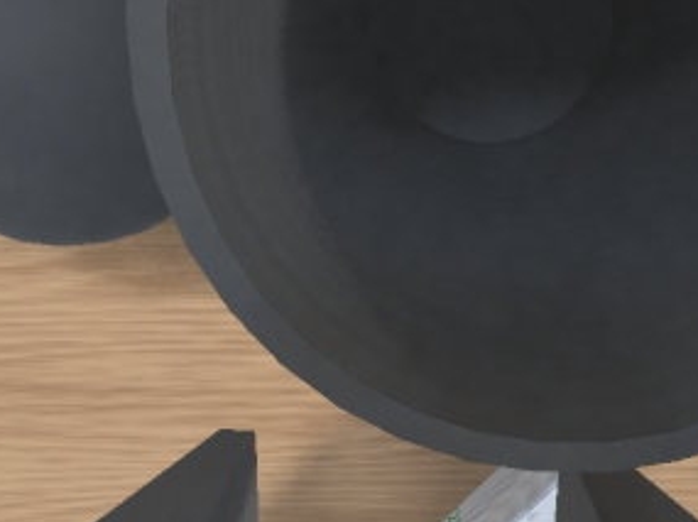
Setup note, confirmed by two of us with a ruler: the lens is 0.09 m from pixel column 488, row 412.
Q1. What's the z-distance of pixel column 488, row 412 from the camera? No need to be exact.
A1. 0.09 m.

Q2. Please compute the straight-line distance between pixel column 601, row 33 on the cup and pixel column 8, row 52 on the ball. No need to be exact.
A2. Roughly 0.12 m.

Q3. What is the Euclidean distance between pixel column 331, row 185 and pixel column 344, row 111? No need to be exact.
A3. Roughly 0.03 m.

